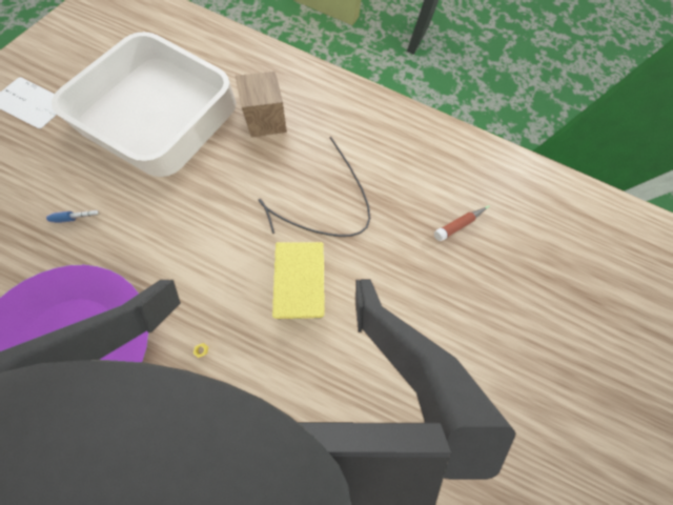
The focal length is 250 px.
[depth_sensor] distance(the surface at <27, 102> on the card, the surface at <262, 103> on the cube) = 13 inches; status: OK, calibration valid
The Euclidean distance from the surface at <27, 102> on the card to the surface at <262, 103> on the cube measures 13 inches.
